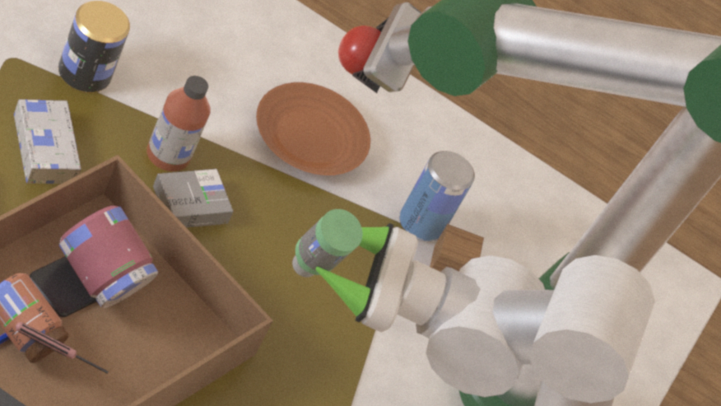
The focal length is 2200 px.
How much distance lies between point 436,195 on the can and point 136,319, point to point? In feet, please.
It's about 1.5 feet.
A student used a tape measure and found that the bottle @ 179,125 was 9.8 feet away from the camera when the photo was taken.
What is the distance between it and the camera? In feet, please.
Using the given value, 9.8 feet.
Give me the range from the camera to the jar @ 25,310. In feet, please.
It's 9 feet away.
